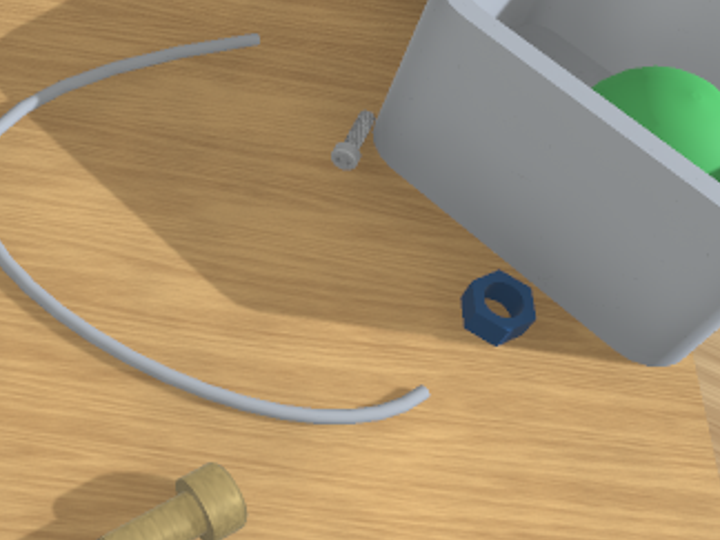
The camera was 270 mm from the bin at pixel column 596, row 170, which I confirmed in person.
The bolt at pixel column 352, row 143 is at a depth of 311 mm.
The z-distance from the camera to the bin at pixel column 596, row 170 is 270 mm.
